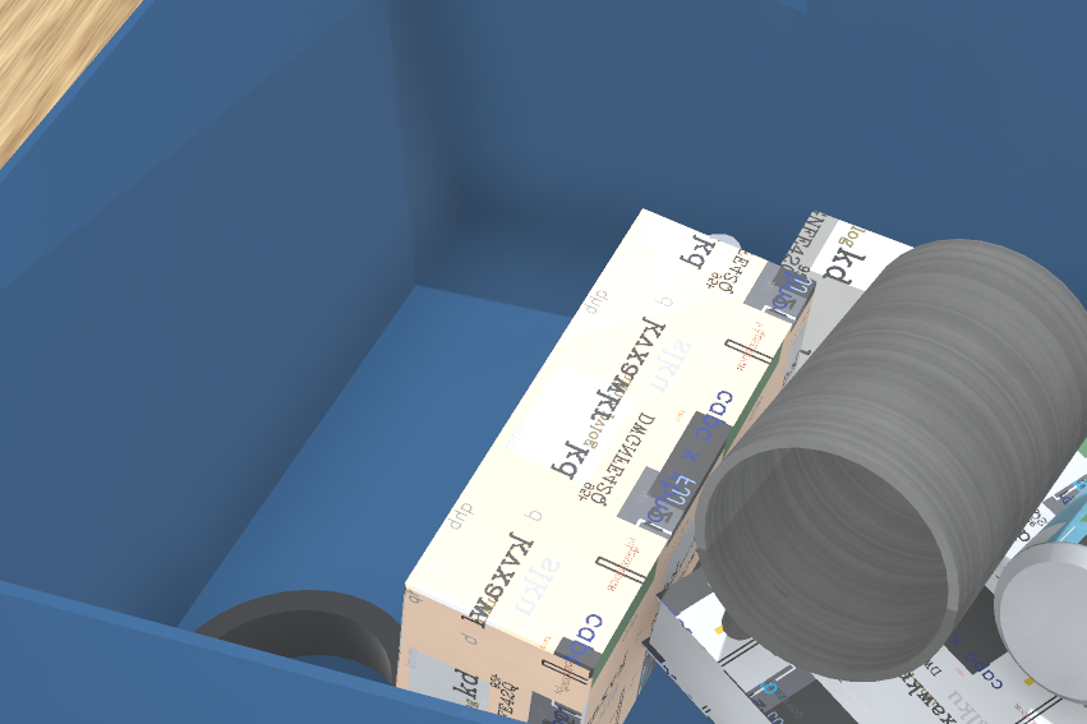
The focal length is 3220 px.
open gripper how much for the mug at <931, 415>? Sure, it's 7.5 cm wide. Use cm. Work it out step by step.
Actual size = 7.5 cm (given)
There's nothing to calculate: the width is 7.5 cm.
